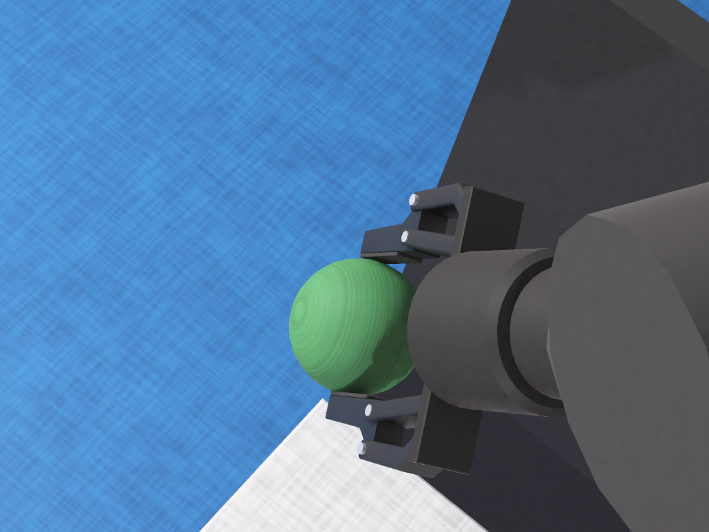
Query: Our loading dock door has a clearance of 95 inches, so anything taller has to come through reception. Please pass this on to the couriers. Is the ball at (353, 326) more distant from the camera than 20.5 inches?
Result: yes
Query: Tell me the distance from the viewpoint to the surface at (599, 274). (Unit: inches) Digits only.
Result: 20.6
